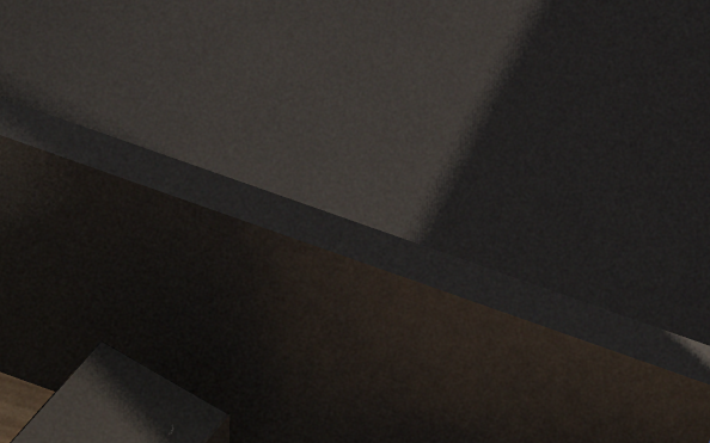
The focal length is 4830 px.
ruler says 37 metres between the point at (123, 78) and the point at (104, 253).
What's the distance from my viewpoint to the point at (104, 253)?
1.43 metres.
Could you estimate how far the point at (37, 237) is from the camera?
1.43 metres.
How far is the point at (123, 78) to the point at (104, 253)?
37 metres can't be right. It looks like about 0.15 metres.
